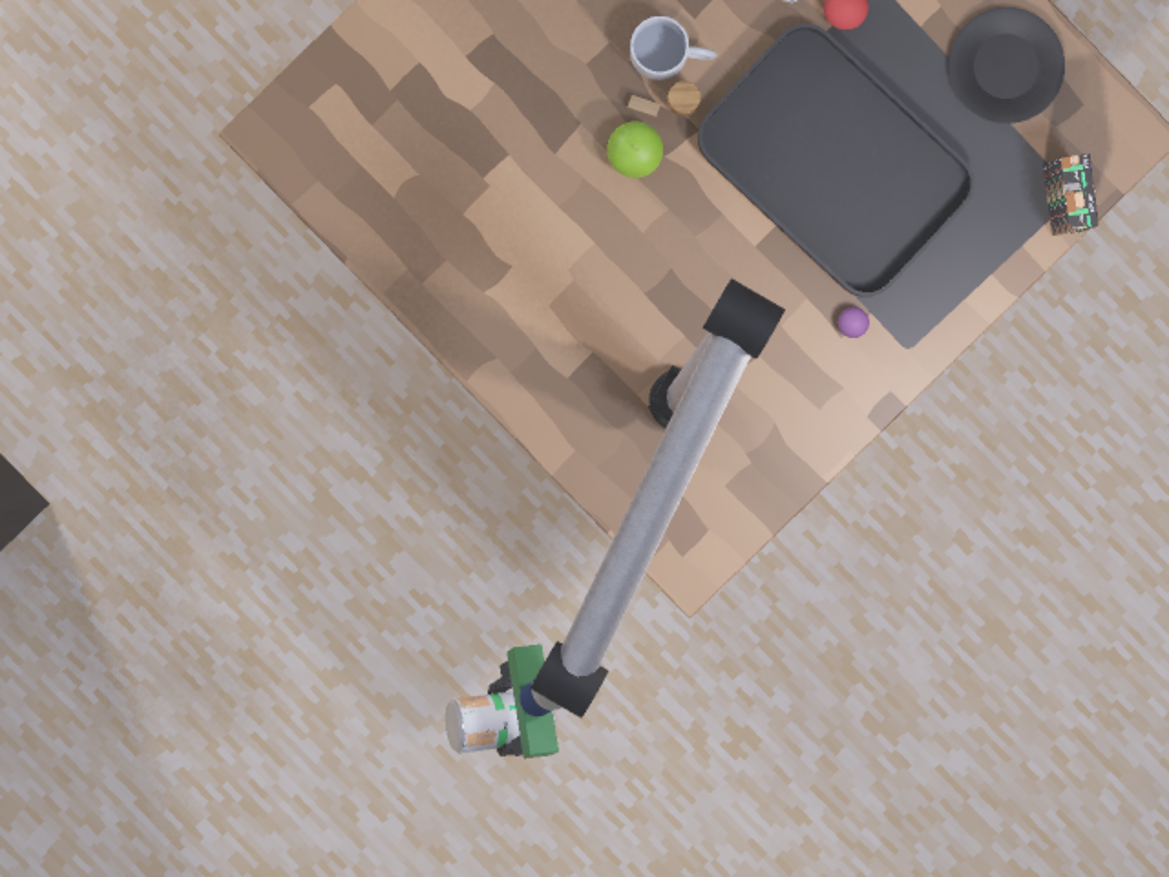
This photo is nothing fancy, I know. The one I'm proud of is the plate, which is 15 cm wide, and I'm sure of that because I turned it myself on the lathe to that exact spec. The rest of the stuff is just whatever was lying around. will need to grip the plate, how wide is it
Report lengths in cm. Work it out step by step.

True span: about 15.0 cm, as given
There's nothing to calculate: the width is 15.0 cm.
